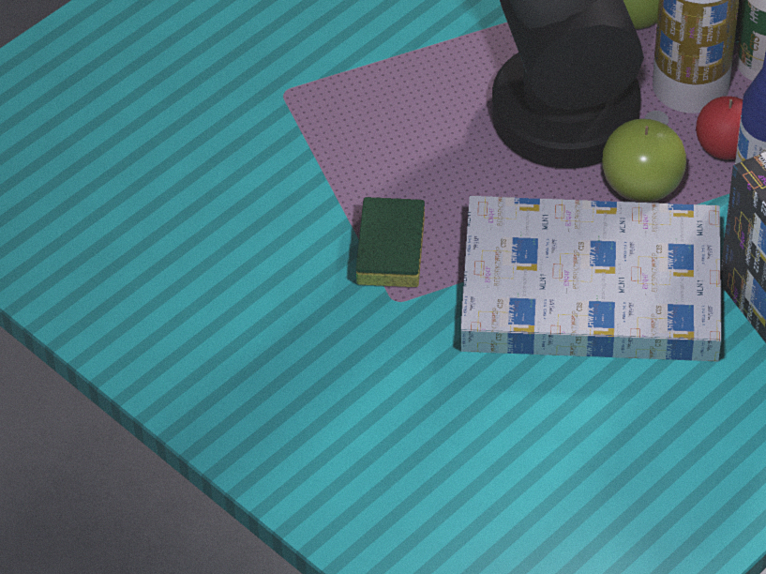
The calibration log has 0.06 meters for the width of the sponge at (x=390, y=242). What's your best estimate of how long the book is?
About 0.24 meters.
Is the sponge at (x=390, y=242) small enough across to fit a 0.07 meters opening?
Yes.
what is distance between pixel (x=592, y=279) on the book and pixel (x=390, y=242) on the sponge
About 0.2 meters.
